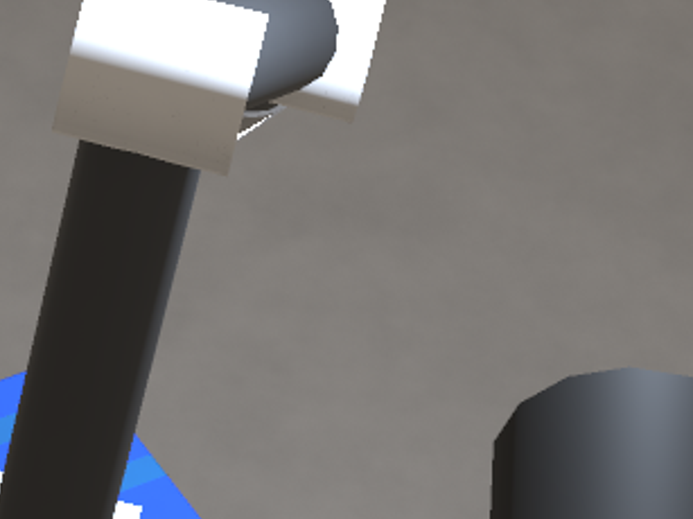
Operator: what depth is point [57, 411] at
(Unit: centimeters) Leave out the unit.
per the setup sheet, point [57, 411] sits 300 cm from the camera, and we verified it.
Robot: 300
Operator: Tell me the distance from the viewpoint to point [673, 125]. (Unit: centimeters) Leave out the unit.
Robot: 465
